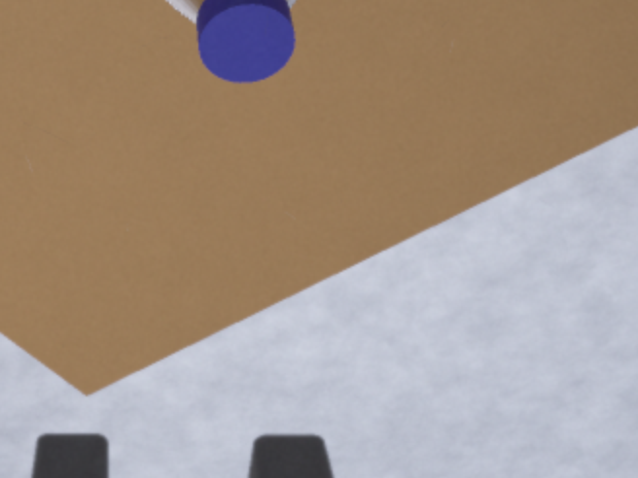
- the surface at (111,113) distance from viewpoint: 23 inches.
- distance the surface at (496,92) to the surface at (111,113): 7.6 inches.
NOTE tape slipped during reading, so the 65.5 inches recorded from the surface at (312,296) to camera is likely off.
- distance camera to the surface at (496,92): 24 inches.
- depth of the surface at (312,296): 69.4 inches.
